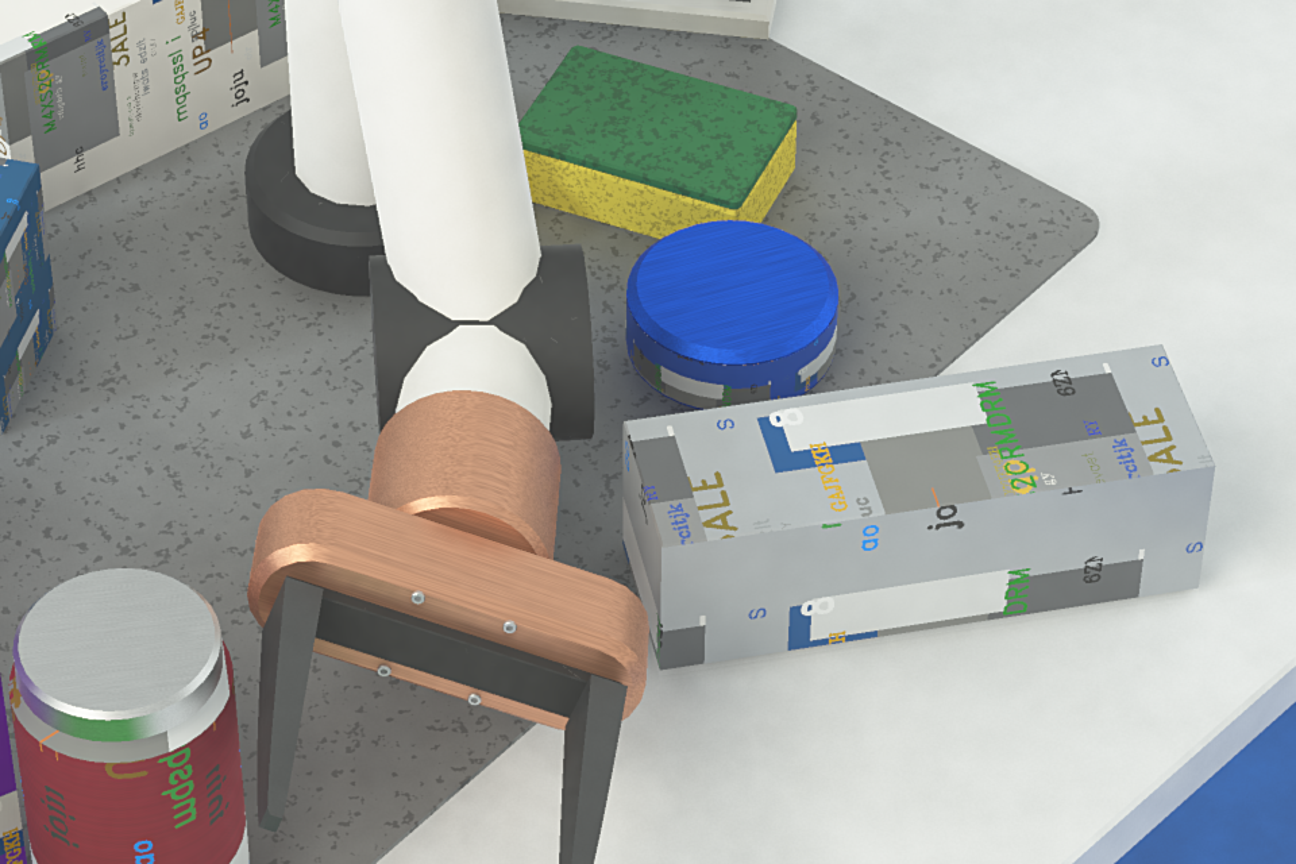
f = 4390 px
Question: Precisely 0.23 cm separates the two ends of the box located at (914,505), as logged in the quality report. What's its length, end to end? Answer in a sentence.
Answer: 0.23 cm can't be right. It looks like about 0.23 metres.

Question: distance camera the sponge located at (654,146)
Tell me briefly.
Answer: Depth: 1.82 metres.

